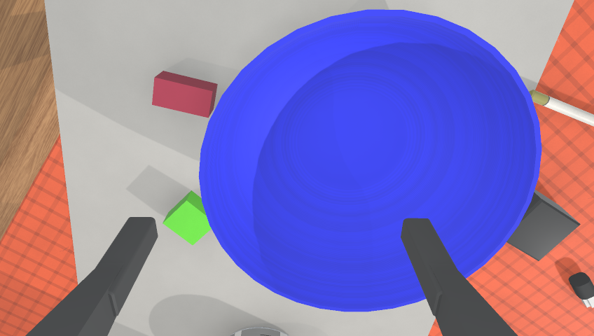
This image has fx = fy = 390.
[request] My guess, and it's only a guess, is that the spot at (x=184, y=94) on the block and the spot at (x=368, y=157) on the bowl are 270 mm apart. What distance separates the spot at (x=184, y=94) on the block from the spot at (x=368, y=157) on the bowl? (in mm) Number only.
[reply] 141
